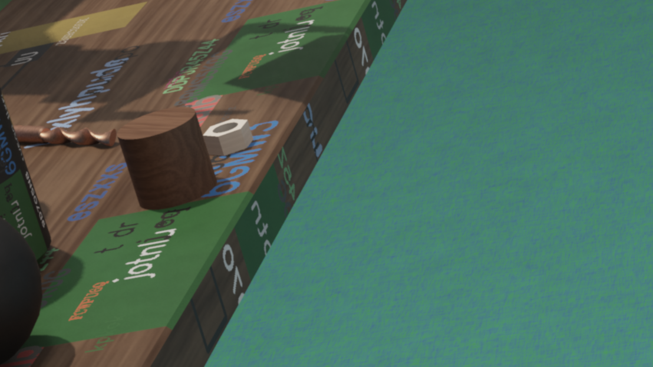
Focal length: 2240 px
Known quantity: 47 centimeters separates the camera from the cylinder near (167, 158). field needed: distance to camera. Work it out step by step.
Distance from the camera = 47.0 cm (as stated)
There's nothing to calculate: the depth is 47.0 cm.
